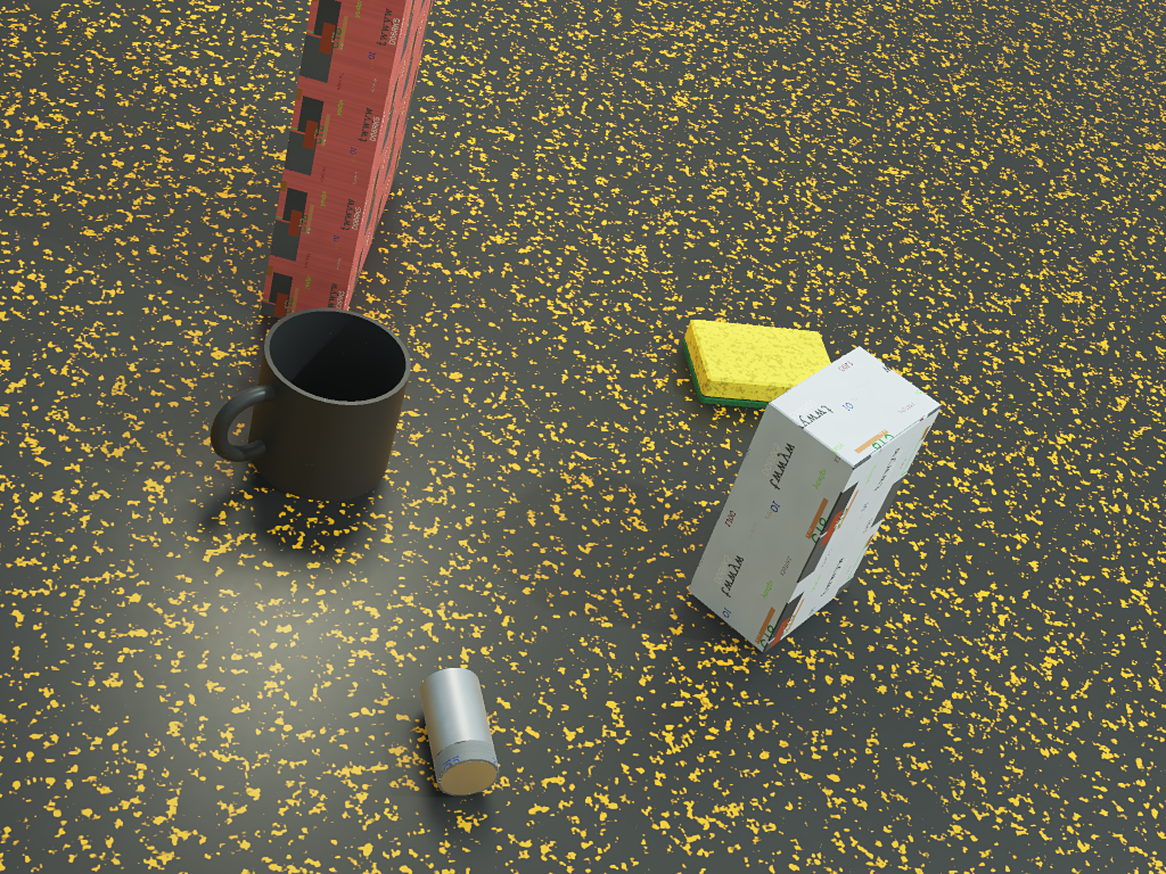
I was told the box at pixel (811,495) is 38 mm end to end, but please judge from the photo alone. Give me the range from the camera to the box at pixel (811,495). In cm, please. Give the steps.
Actual size ≈ 18.5 cm
Edges: (737, 631), (878, 359)
Size in pixels = sqrt((878 - 737)^2 + (631 - 359)^2) = 306 px
Focal length ≈ 1730 px
Distance = focal length * actual size / size in pixels = 1730 * 18.5 / 306 = 104.6 cm
